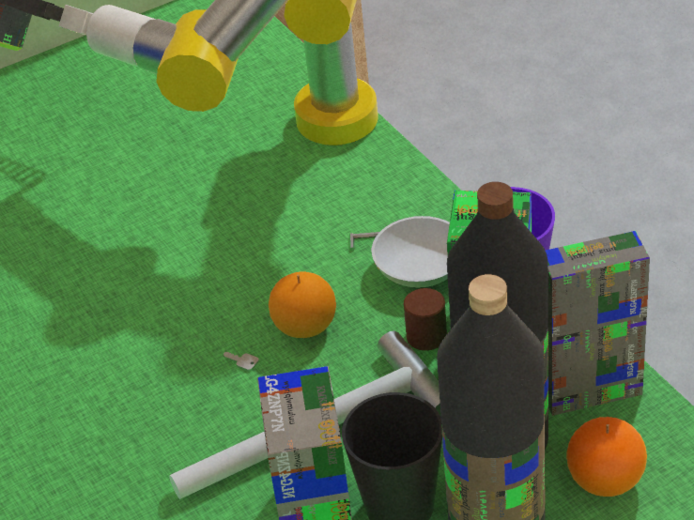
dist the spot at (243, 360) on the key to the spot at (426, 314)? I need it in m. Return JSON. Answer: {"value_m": 0.19}
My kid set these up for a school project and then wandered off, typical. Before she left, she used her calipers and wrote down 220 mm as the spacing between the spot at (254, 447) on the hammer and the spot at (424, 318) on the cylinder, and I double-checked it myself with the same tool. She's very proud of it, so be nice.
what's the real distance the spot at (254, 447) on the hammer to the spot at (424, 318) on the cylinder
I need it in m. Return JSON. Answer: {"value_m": 0.22}
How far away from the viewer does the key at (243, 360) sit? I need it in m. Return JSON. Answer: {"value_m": 1.75}
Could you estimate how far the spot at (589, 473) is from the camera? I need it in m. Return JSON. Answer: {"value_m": 1.55}
